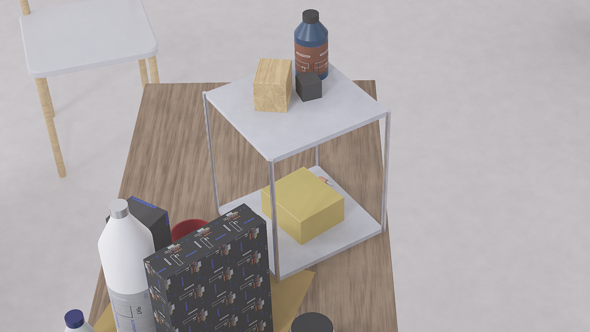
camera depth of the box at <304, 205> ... 5.9 feet.
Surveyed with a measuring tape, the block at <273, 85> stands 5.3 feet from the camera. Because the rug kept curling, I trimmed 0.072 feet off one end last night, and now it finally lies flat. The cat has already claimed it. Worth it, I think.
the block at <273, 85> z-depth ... 5.3 feet.
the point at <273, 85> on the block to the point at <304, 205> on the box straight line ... 0.9 feet.
